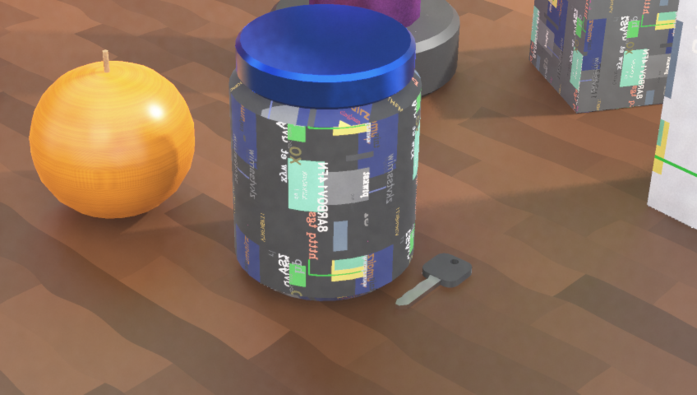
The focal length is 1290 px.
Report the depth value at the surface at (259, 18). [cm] 54.6
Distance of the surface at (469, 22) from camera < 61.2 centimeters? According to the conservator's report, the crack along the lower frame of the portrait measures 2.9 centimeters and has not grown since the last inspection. no
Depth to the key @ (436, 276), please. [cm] 56.9
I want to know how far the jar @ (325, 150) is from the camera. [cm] 51.2
